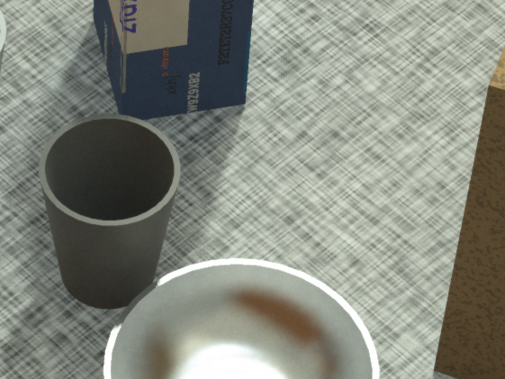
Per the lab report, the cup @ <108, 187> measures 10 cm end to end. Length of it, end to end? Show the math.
Actual span = 10.0 cm, as given
Answer: 10.0 cm
